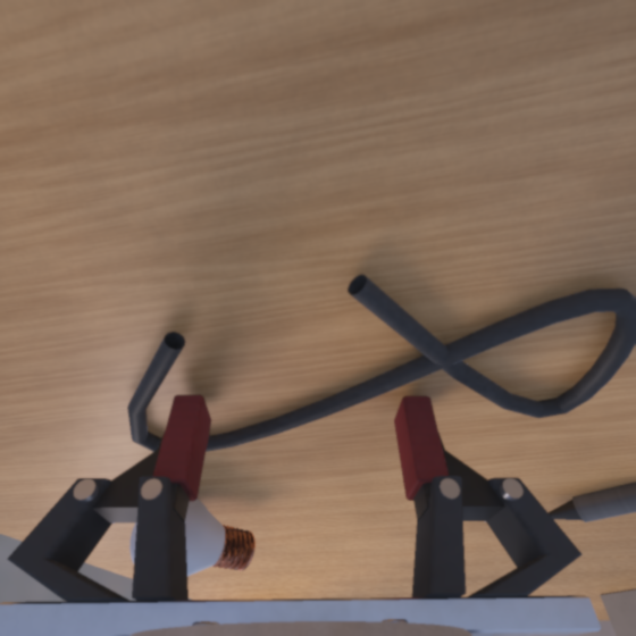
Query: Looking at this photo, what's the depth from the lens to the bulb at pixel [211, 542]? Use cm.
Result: ~16.5 centimetres
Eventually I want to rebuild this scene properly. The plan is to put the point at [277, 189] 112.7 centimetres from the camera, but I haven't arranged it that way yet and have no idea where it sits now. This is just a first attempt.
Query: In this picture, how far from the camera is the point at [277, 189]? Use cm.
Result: ~6.7 centimetres
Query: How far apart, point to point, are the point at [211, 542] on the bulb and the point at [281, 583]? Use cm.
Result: ~22.1 centimetres
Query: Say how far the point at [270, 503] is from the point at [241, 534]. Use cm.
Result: ~1.8 centimetres
